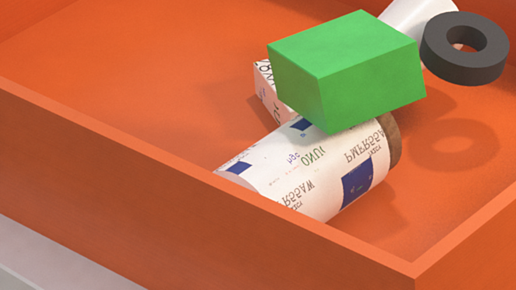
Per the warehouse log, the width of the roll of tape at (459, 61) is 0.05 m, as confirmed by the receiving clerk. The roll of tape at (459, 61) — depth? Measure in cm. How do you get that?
Actual span: about 5.0 cm (given)
Edges: (422, 38), (506, 59)
Apparent span = sqrt((506 - 422)^2 + (59 - 38)^2) = 87 px
Focal length: about 2000 px
Depth = focal length * actual span / apparent span = 2000 * 5.0 / 87 = 114.9 cm
